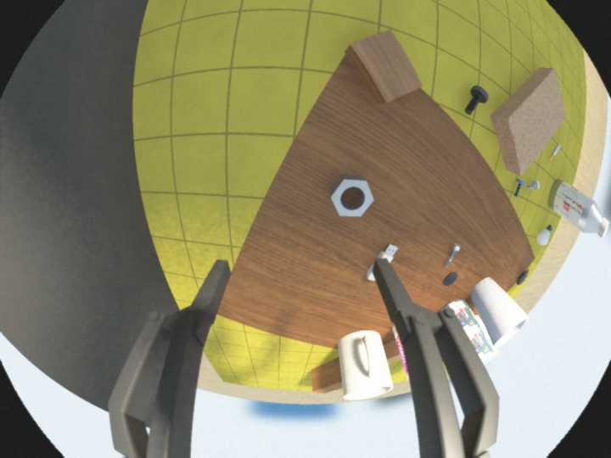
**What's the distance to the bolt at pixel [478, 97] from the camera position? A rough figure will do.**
5 inches

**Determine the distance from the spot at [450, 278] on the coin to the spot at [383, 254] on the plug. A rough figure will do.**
5 inches

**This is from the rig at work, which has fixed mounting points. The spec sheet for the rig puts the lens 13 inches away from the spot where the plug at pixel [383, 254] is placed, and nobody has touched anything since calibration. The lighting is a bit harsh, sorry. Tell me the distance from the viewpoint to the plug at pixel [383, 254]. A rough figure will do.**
13 inches

